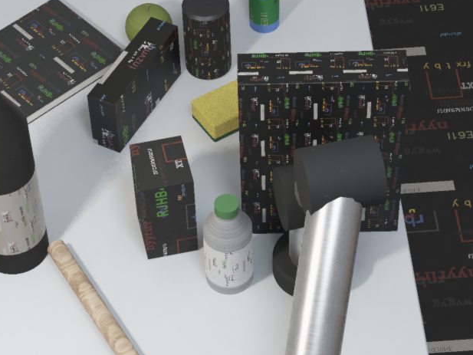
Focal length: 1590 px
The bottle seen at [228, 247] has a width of 0.06 m.
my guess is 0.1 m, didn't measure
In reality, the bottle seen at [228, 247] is 0.06 m wide.
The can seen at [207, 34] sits 2.19 m from the camera.
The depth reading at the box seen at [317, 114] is 1.9 m.
